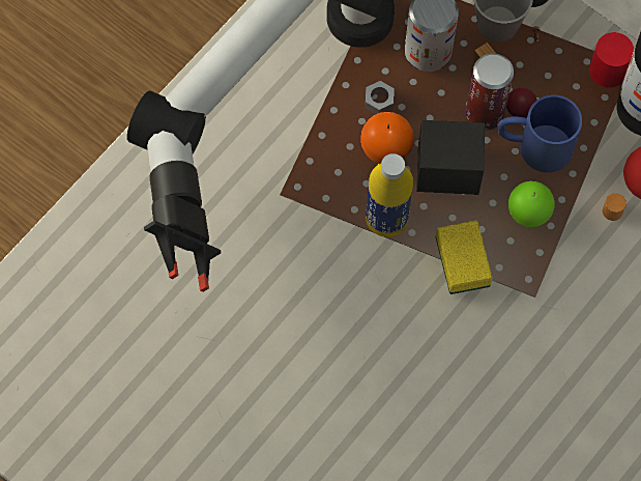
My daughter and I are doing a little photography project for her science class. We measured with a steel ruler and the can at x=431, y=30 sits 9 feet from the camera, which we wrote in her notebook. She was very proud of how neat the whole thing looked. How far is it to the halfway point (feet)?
4.5 feet

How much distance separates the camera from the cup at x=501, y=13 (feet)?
9.5 feet

